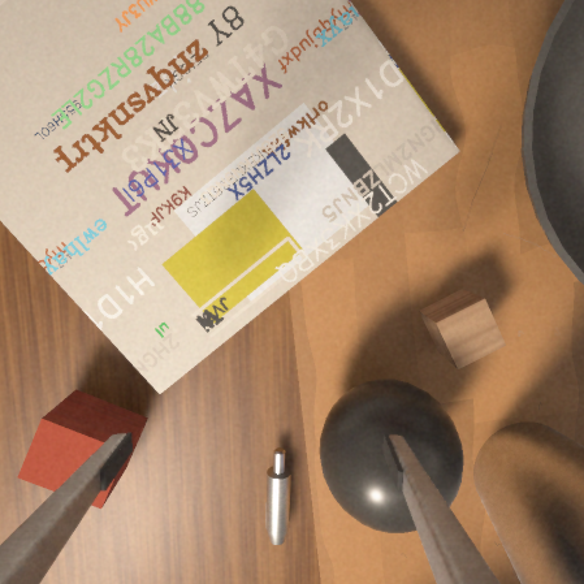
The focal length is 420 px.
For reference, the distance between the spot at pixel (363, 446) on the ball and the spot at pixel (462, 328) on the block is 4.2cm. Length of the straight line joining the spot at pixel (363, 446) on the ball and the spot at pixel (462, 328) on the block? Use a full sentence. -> A string stretched from the spot at pixel (363, 446) on the ball to the spot at pixel (462, 328) on the block would measure 4.2cm.
